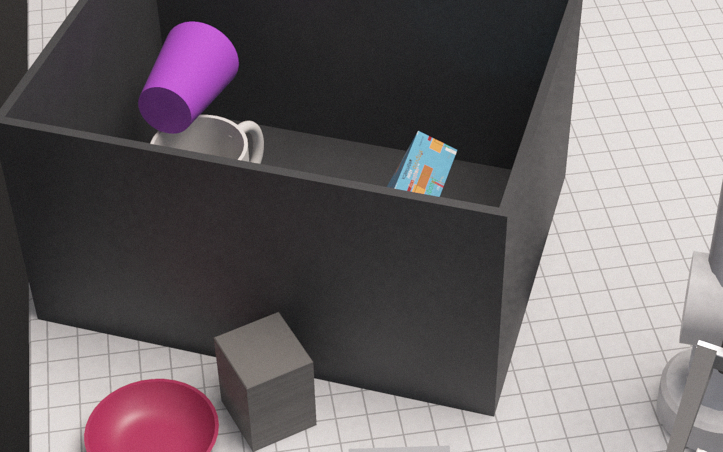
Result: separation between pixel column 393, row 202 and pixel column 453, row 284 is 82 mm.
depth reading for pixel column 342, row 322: 1172 mm
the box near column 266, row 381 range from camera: 1129 mm
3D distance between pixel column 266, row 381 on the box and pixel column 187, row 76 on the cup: 285 mm
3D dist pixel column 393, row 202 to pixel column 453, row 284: 82 mm
